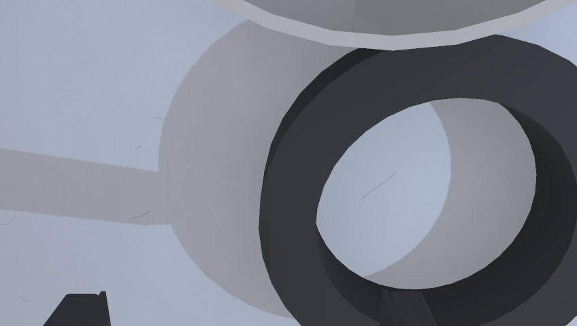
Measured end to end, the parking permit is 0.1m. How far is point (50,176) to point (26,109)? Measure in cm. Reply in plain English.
The straight-line distance between point (50,176) and point (26,109) is 2.3 centimeters.
